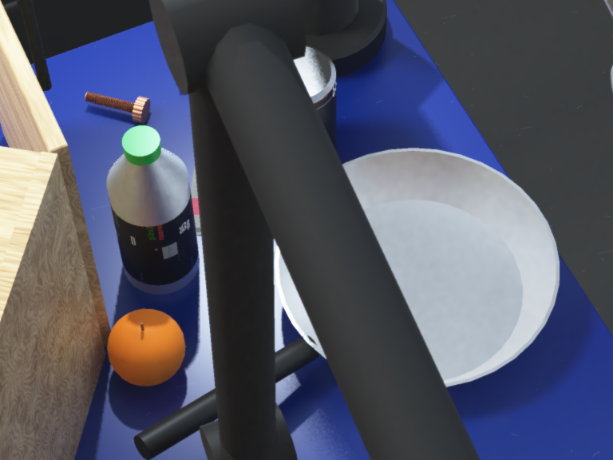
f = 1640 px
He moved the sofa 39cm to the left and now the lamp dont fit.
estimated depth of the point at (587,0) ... 280cm
